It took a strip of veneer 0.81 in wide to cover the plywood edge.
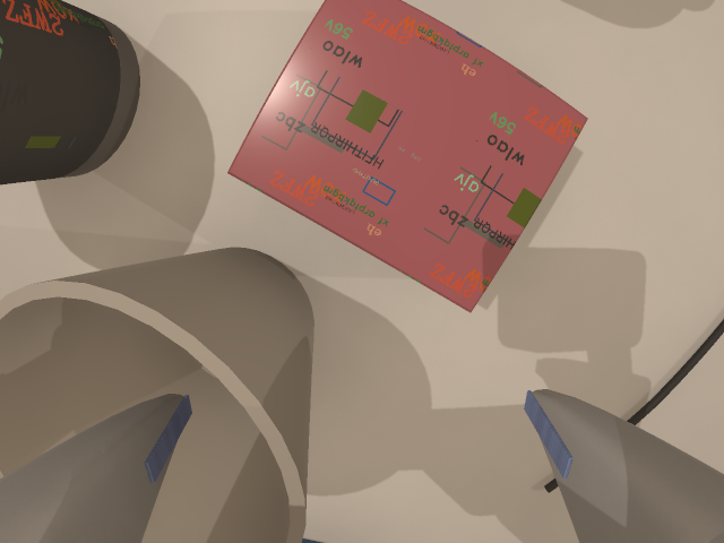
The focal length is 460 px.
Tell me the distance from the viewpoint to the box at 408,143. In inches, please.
4.6

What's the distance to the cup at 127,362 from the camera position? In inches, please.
5.5

